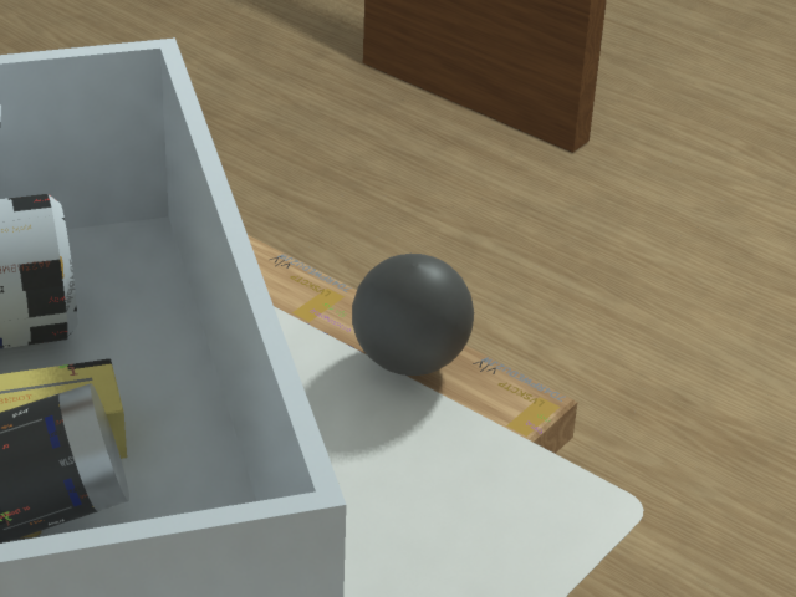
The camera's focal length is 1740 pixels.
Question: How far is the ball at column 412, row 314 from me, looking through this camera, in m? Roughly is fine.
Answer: That's 0.91 m.

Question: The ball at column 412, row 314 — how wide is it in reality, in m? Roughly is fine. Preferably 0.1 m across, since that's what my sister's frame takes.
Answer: Maybe 0.06 m.

